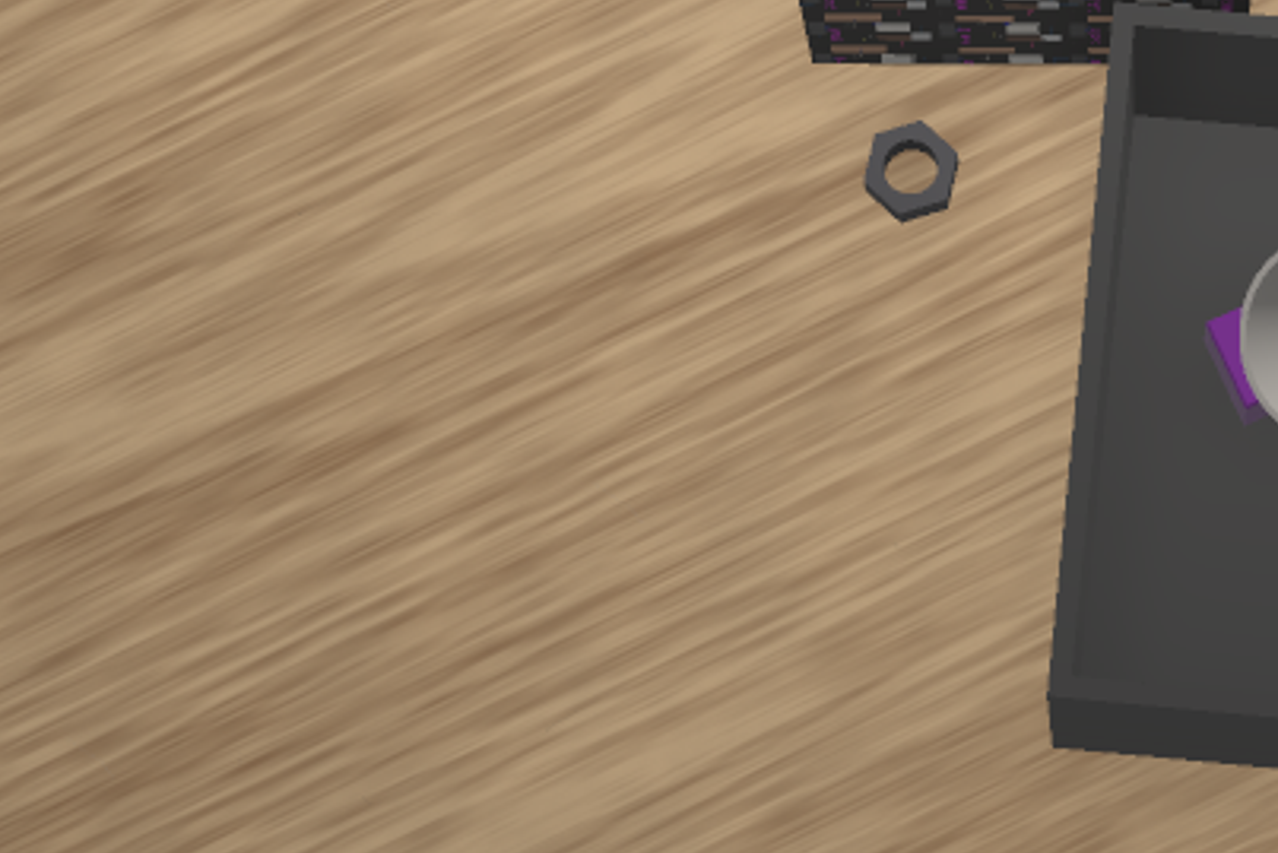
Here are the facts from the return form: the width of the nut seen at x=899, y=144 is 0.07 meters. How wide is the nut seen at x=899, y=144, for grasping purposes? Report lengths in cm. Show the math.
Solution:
True span ≈ 7.0 cm (given)
So the width is 7.0 cm.
